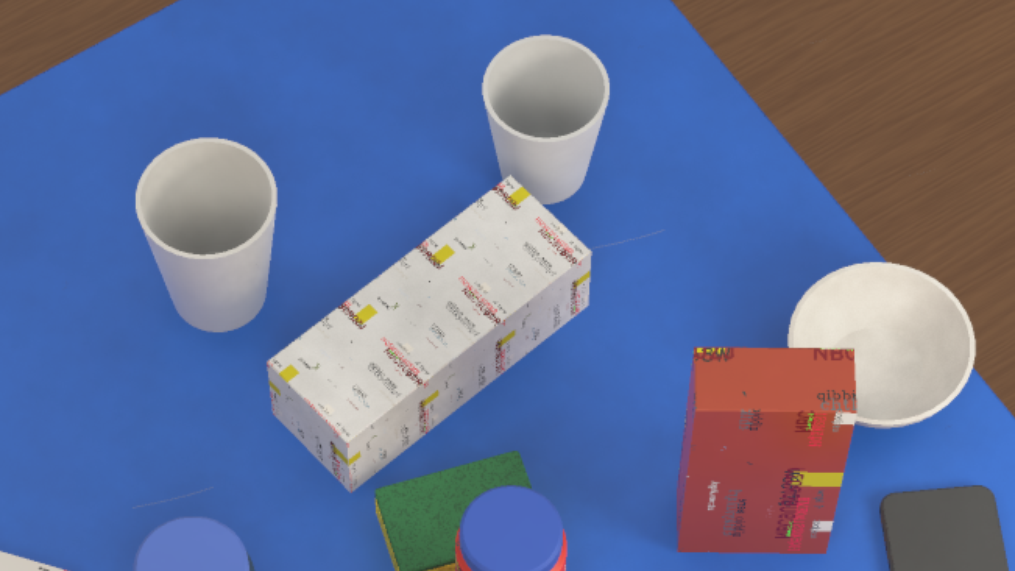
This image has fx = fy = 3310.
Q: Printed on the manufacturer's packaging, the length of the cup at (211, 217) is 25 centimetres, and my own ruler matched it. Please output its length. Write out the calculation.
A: Physical span: about 25.0 cm (as stated)
Answer: 25.0 cm
